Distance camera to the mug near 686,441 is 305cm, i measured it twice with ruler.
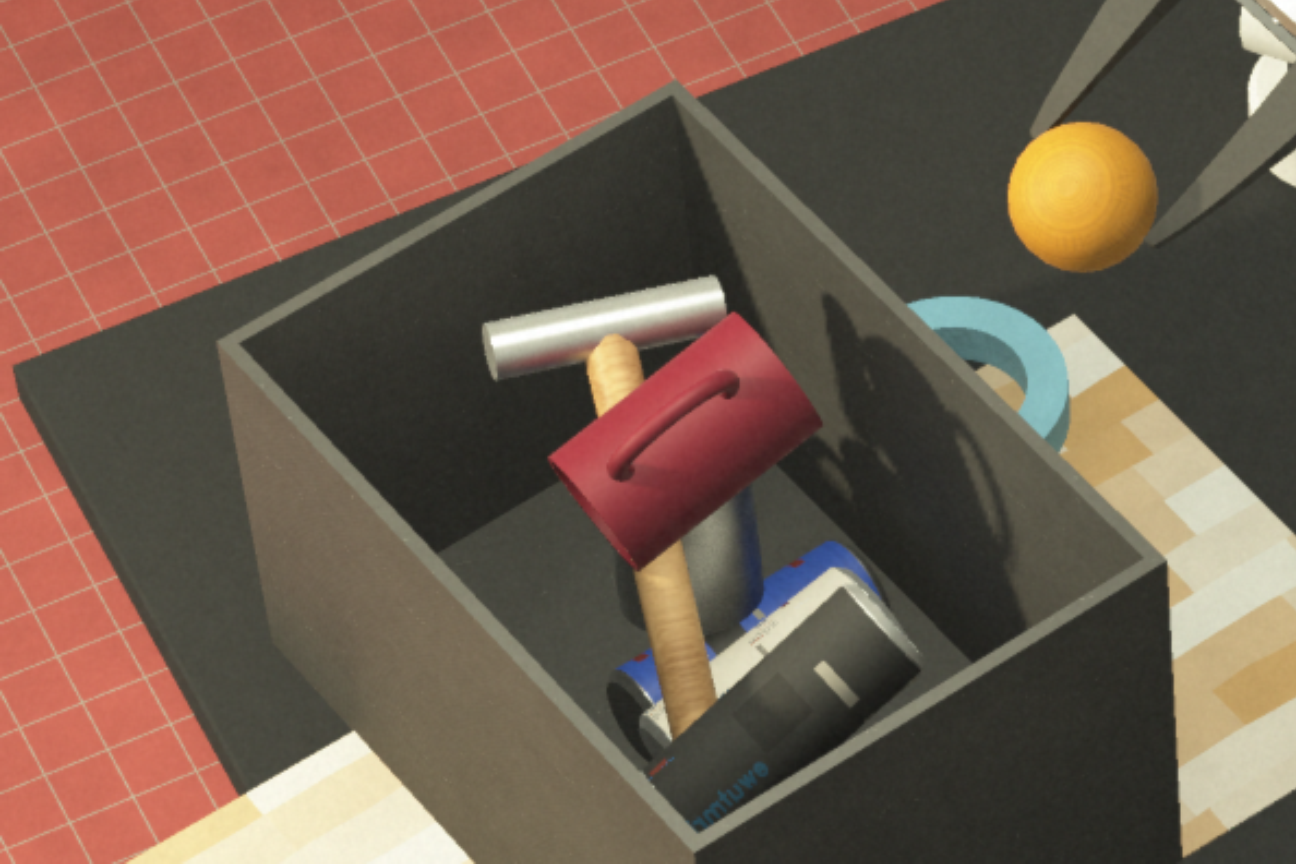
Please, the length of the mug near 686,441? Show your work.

Distance from the camera ≈ 305.0 cm, as given
Edges: (589, 517), (783, 365)
Size in the image = sqrt((783 - 589)^2 + (517 - 365)^2) = 246 px
Focal length ≈ 7900 px
Actual size = distance from the camera * size in the image / focal length = 305.0 * 246 / 7900 = 9.5 cm
